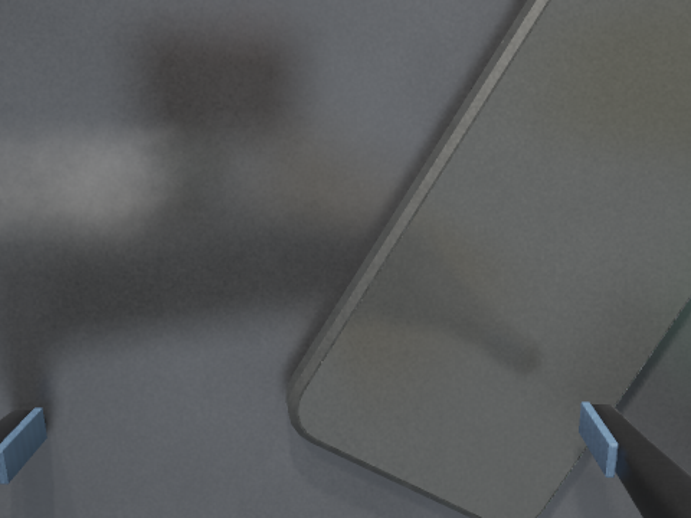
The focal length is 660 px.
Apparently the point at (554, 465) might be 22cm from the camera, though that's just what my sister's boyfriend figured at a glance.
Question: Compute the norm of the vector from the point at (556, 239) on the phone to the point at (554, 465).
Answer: 5.4cm.

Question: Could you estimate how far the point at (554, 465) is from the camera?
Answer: 15.1cm.

